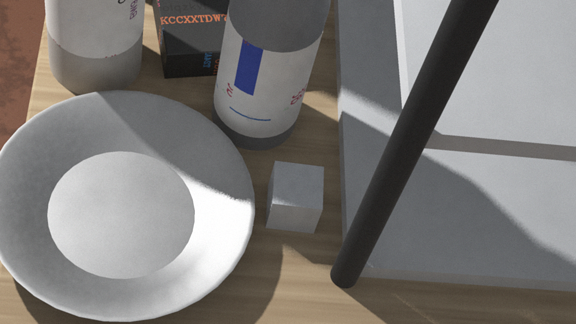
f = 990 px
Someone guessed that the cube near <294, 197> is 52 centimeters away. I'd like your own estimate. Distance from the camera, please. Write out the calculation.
True size ≈ 3.4 cm
Edge pixels: (267, 194), (322, 200)
Size in the image = sqrt((322 - 267)^2 + (200 - 194)^2) = 55 px
Distance from the camera = focal length * true size / size in the image = 990 * 3.4 / 55 = 61.2 cm
